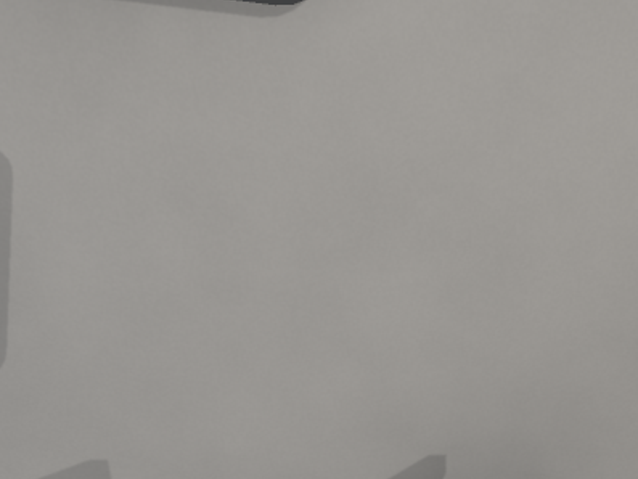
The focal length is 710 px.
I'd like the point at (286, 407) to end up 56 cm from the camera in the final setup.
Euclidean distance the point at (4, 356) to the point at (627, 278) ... 13 cm.
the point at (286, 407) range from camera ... 16 cm.
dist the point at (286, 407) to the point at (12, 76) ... 8 cm.
